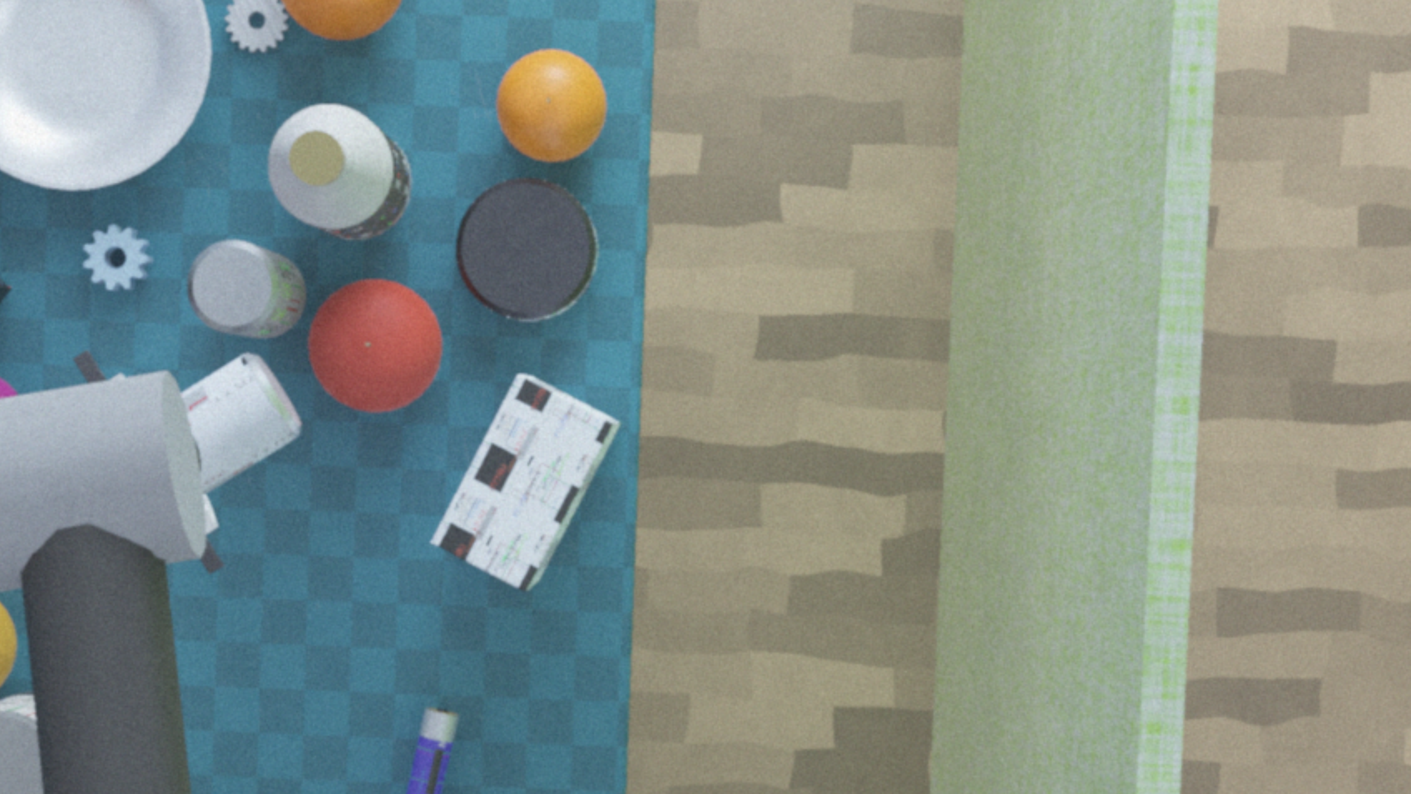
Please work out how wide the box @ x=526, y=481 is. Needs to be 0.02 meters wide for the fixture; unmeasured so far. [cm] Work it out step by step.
Distance from the camera ≈ 188.8 cm
Opposite edges: (477, 457), (574, 508)
Span in pixels = √((574 - 477)² + (508 - 457)²) = 110 px
Focal length ≈ 3320 px
True span = distance from the camera · span in pixels / focal length = 188.8 · 110 / 3320 = 6.3 cm
